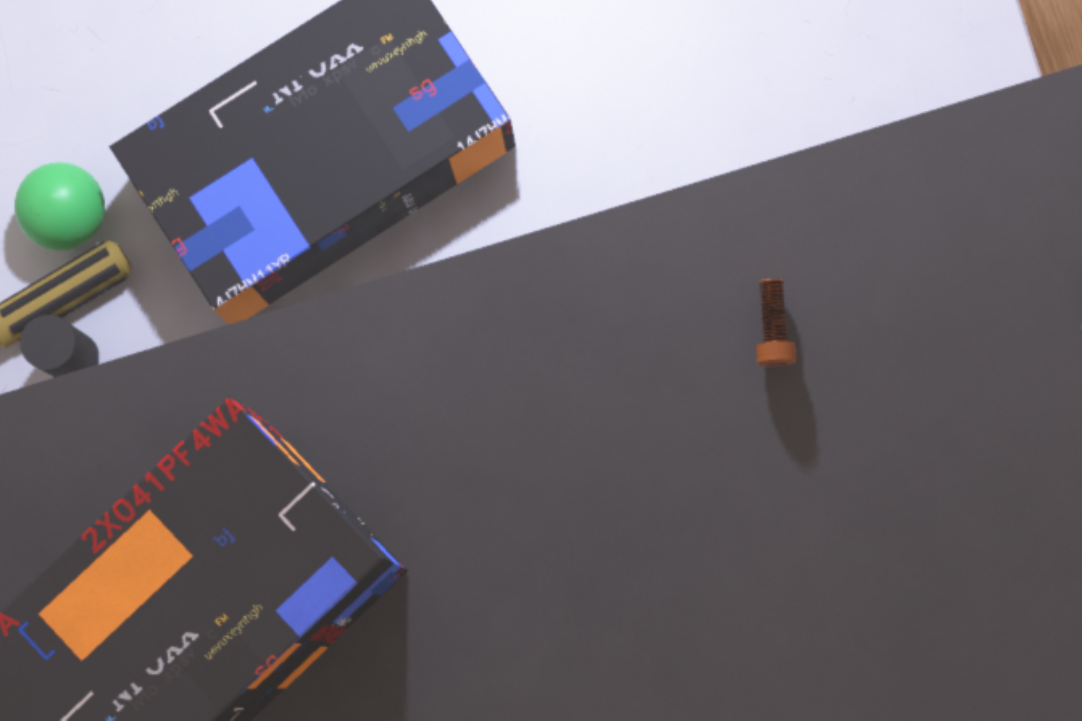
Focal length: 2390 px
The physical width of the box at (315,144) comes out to 10.4 centimeters.
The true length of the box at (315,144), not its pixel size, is 16.5 centimeters.
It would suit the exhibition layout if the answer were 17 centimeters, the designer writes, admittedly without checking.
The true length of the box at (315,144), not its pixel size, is 16.5 centimeters.
